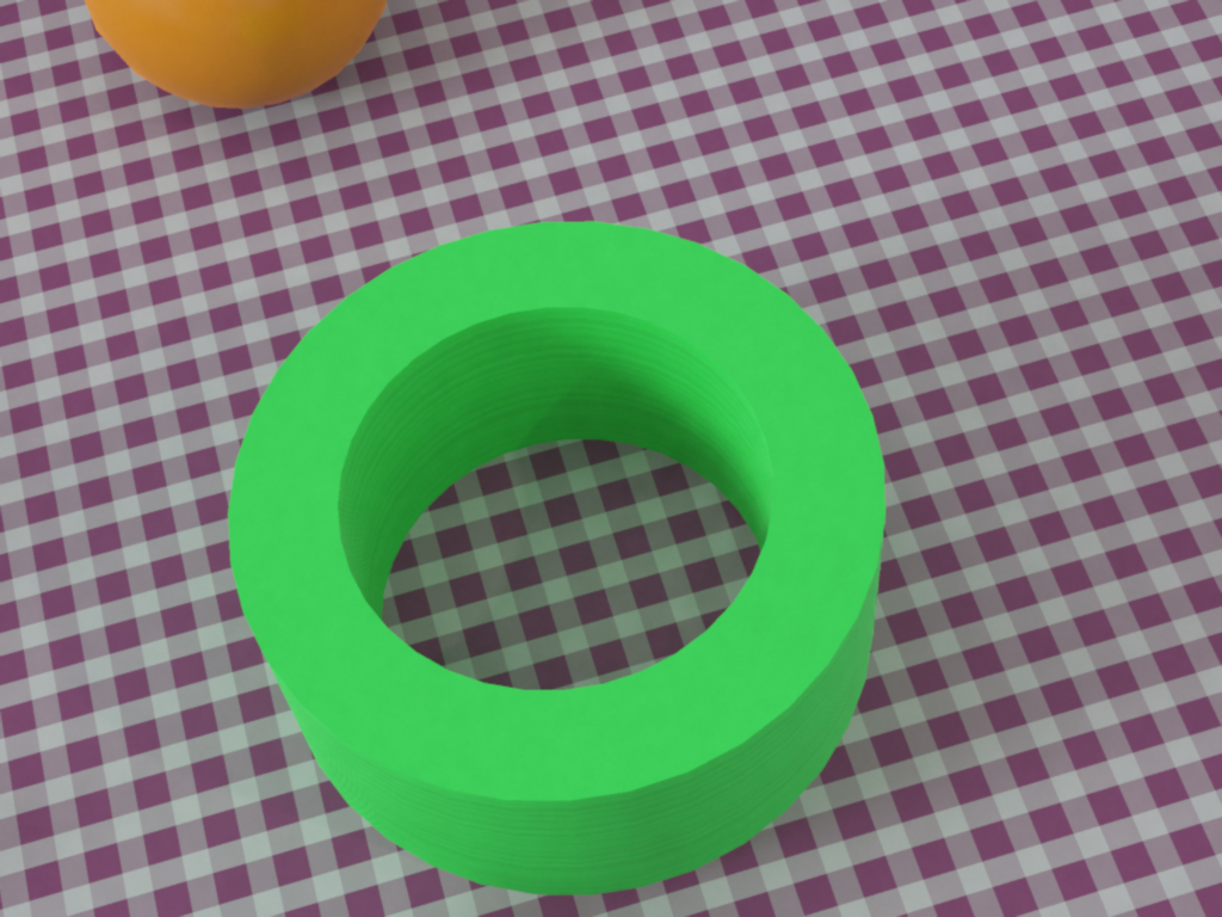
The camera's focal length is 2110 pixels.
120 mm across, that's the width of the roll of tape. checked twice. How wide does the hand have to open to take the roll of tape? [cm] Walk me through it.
True span = 12.0 cm (your figure)
Answer: 12.0 cm
